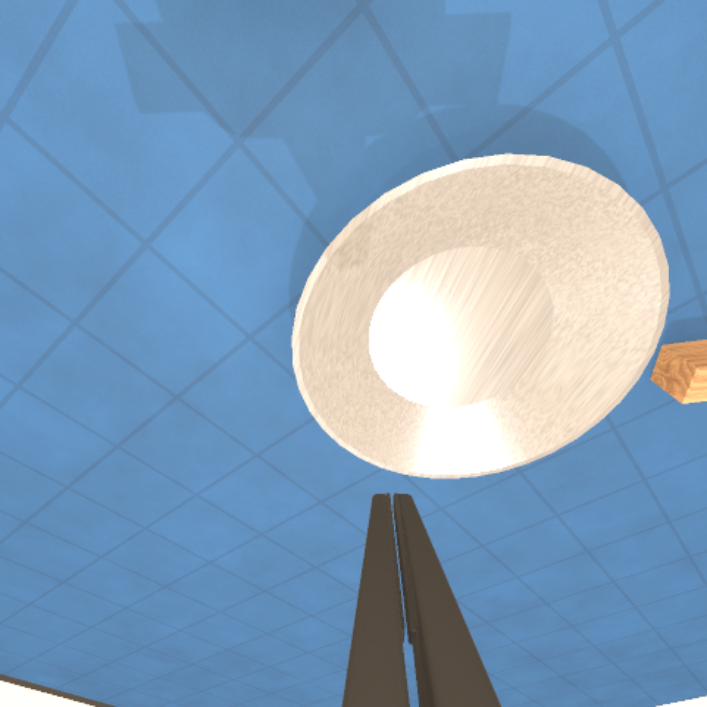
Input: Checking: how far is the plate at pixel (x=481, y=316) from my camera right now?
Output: That's 15.8 cm.
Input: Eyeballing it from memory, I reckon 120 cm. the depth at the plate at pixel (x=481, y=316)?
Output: Around 15.8 cm.
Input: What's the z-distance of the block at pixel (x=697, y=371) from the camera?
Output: Roughly 15.5 cm from the viewpoint.
